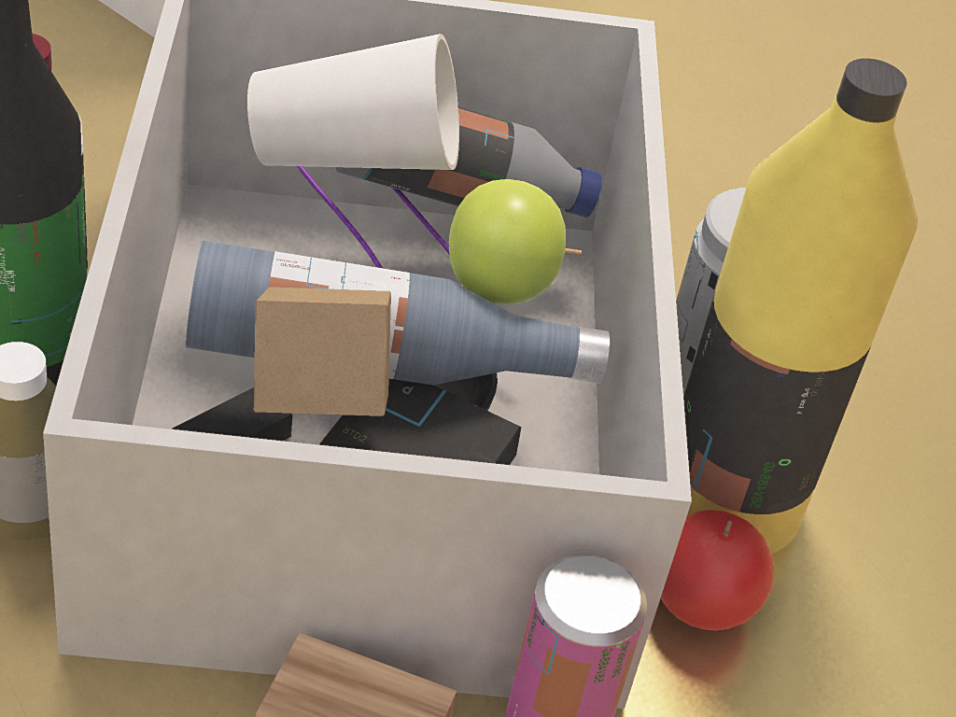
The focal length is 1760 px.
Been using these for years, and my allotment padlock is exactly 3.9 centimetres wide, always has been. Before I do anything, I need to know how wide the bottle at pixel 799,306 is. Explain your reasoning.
Depth ≈ 91.4 cm
Endpoints: (722, 266), (878, 327)
Apparent span = sqrt((878 - 722)^2 + (327 - 266)^2) = 168 px
Real span = depth * apparent span / focal length = 91.4 * 168 / 1760 = 8.7 cm
